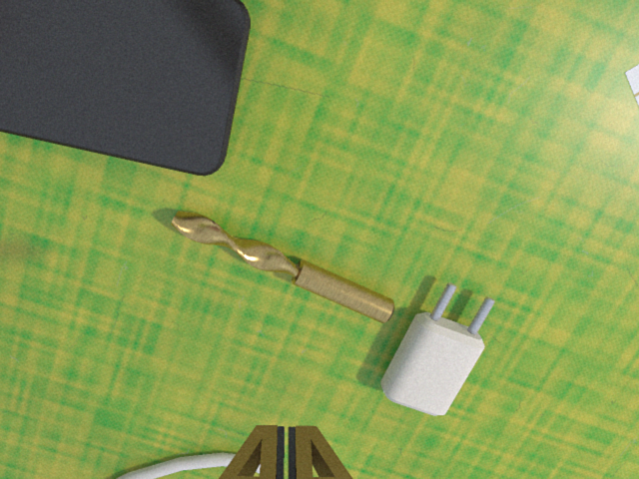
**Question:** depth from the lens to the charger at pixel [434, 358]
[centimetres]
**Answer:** 23 centimetres

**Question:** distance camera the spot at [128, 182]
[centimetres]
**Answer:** 21.3 centimetres

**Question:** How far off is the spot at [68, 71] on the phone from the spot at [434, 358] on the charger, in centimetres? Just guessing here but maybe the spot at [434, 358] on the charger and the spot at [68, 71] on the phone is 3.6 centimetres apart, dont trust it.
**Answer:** 19.5 centimetres

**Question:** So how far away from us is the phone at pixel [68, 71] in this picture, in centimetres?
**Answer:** 18.9 centimetres

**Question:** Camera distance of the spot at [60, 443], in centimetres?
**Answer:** 25.5 centimetres

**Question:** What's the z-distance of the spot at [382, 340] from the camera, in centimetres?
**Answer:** 24.5 centimetres

